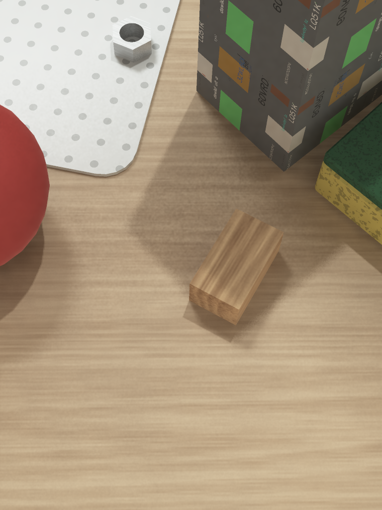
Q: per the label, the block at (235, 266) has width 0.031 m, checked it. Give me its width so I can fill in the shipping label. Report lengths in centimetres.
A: 3.1 cm
